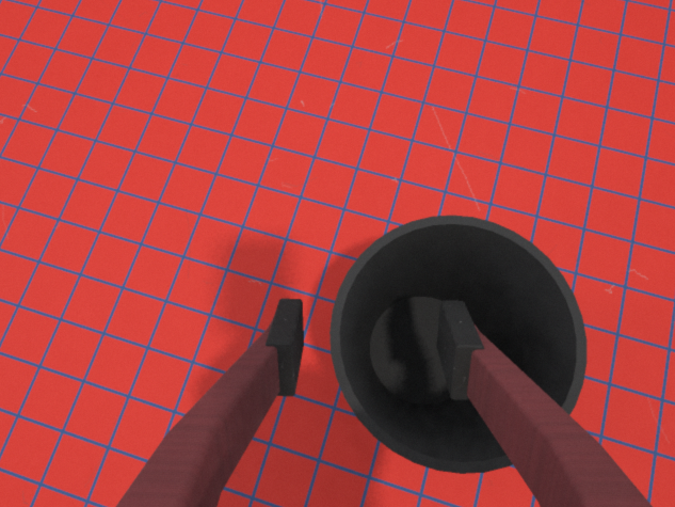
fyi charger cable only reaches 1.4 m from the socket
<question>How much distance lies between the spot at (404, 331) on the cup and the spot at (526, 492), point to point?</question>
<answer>In the real scene, the spot at (404, 331) on the cup and the spot at (526, 492) are separated by 0.083 m, point to point.</answer>
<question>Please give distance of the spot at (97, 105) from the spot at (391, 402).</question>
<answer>The vector from the spot at (97, 105) to the spot at (391, 402) has a length of 0.213 m.</answer>
